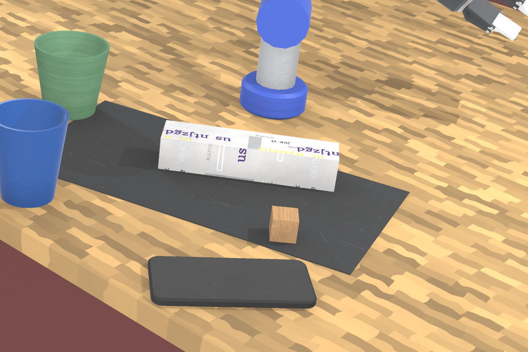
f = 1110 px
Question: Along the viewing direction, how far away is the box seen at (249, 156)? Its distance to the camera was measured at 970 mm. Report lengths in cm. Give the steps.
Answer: Distance from the camera = 97.0 cm, as given
Answer: 97.0 cm
